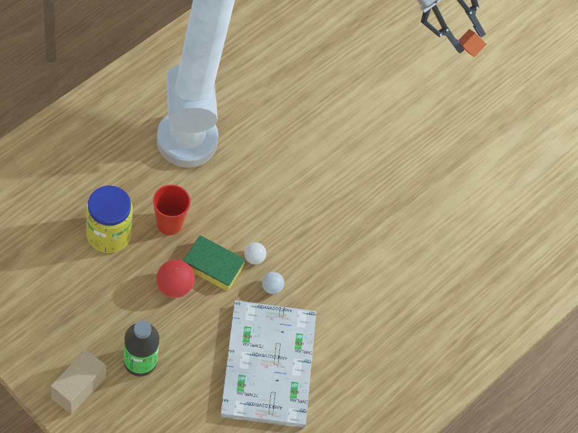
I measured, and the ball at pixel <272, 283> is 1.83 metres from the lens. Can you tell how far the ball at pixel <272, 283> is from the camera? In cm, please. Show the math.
Distance ≈ 183.0 cm, as given
No estimate is needed, so the answer is 183.0 cm.
